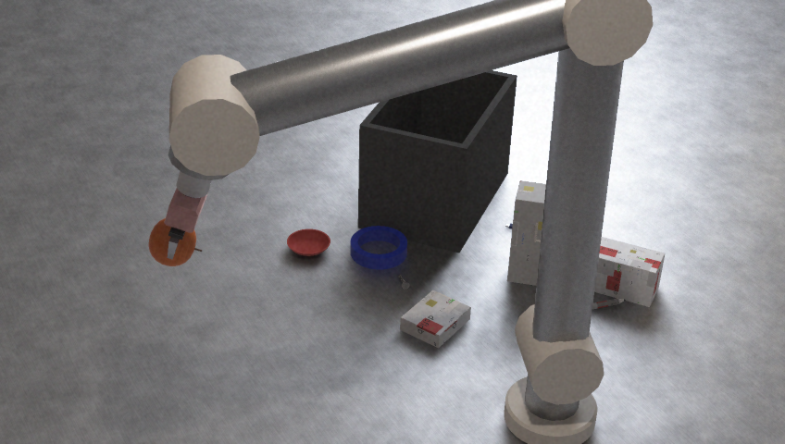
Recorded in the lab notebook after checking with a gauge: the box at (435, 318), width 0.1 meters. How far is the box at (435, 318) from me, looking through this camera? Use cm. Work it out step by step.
Real size = 10.0 cm (given)
Edge pixels: (412, 307), (459, 329)
Size in pixels = √((459 − 412)² + (329 − 307)²) = 52 px
Focal length ≈ 1240 px
Distance = focal length × real size / size in pixels = 1240 × 10.0 / 52 = 238.5 cm
